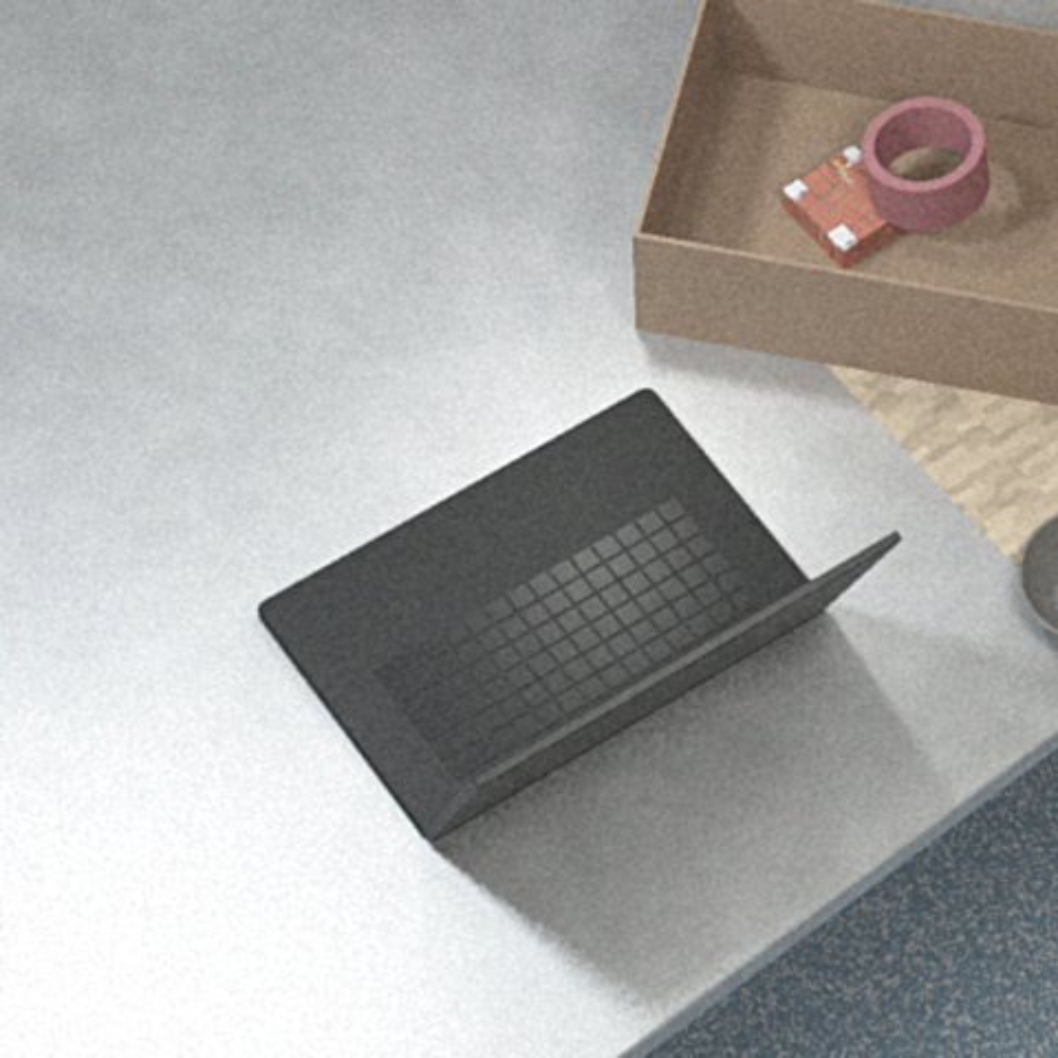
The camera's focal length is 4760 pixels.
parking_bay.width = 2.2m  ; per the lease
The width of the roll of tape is 0.09m.
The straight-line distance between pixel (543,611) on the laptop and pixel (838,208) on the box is 0.42m.
